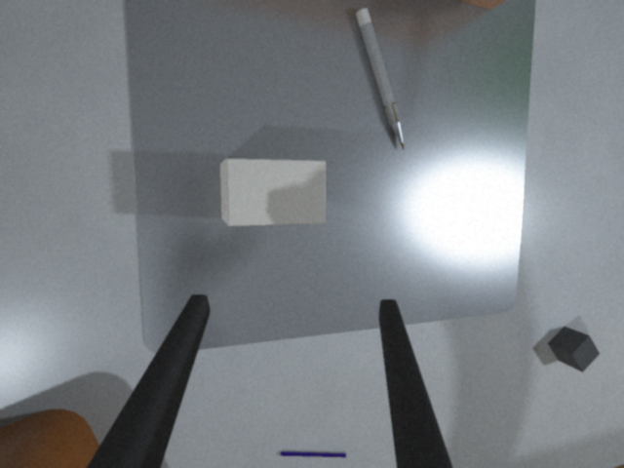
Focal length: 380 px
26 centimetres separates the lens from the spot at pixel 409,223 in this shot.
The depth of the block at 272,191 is 18.2 centimetres.
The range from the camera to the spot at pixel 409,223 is 26 centimetres.
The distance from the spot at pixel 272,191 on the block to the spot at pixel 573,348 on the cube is 27.1 centimetres.
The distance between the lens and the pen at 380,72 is 23.4 centimetres.
